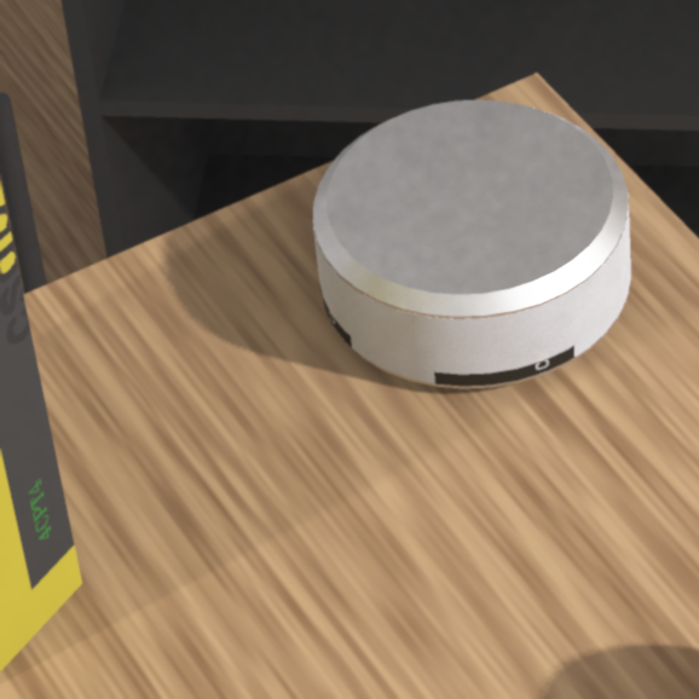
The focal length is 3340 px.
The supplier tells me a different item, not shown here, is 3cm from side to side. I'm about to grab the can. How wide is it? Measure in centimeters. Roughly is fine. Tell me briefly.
Edge to edge, the can spans 8cm.
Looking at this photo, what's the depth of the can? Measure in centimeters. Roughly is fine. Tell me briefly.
Seen from the camera, the can lies at a depth of 88cm.
